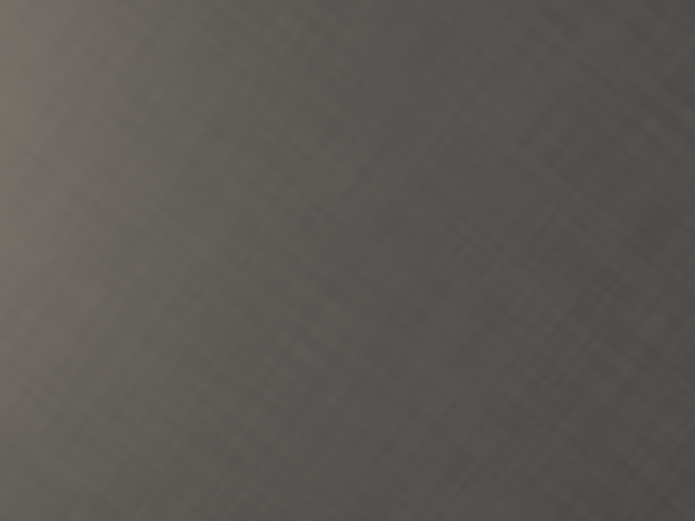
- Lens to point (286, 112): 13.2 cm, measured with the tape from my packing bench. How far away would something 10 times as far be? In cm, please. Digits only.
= 132
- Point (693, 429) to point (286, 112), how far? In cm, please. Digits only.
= 6
